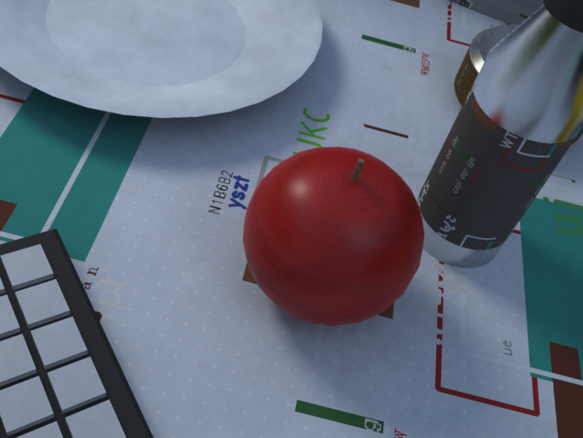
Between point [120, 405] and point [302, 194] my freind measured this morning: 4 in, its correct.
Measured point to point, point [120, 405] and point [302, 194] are 4 in apart.
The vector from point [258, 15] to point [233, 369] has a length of 9.5 in.
